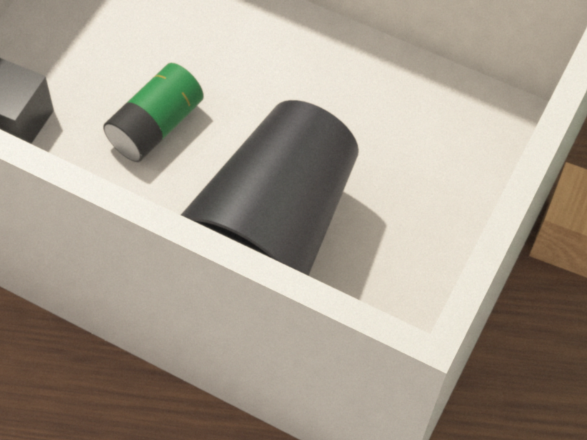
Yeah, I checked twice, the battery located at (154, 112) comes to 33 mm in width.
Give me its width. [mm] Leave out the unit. 33
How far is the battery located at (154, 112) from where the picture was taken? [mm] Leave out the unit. 759
